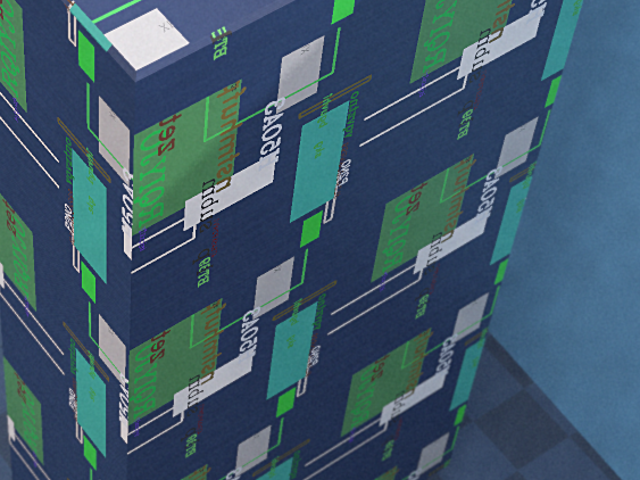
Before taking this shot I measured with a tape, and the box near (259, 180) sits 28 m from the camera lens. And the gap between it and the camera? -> 28 m can't be right. It looks like about 28.2 centimeters.
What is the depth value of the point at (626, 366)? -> about 40.4 centimeters
